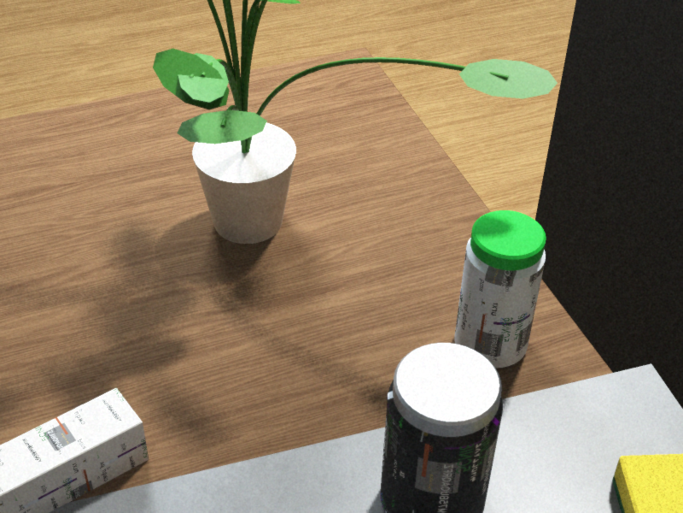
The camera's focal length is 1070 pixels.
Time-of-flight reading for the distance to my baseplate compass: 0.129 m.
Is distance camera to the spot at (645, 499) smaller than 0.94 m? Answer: Yes
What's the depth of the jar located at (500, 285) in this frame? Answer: Depth: 0.799 m.
